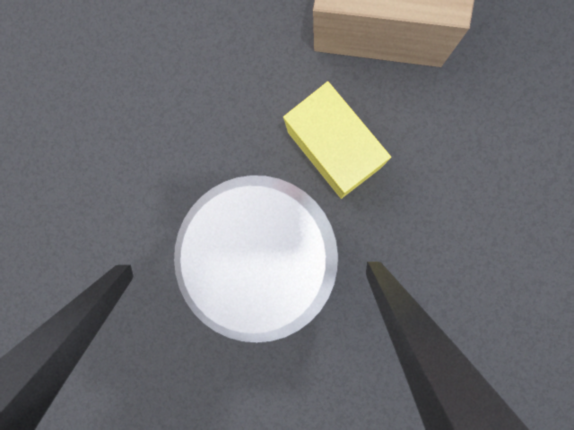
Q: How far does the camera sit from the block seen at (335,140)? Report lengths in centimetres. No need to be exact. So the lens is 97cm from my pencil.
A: 20
